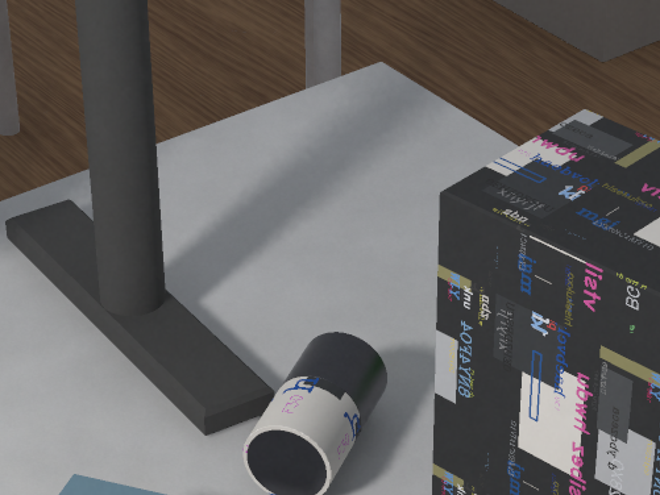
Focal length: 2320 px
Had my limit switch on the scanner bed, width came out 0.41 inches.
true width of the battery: 1.3 inches
